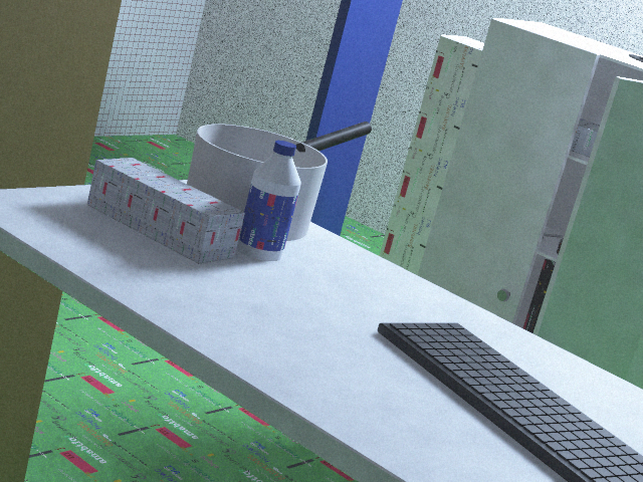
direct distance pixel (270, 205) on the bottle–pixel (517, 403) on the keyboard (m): 0.47
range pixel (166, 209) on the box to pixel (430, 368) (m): 0.44
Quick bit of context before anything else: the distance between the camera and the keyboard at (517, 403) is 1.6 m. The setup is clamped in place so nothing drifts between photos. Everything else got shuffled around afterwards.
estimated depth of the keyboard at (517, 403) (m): 1.6
